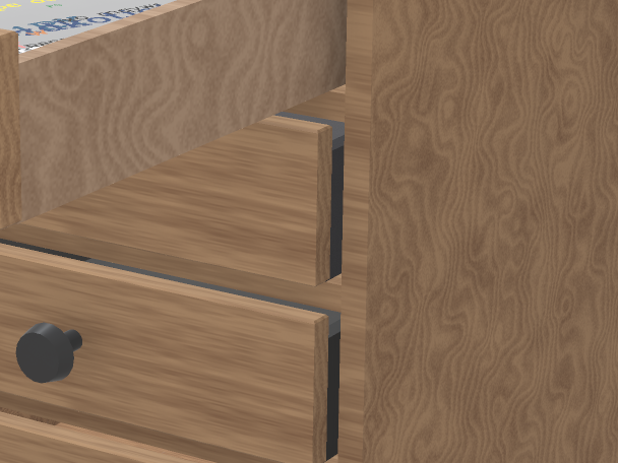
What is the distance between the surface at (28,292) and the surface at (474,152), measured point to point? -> 21.4 cm
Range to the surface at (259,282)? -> 116 cm
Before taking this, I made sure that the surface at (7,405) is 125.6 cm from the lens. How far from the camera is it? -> 125.6 cm
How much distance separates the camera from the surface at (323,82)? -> 111 cm
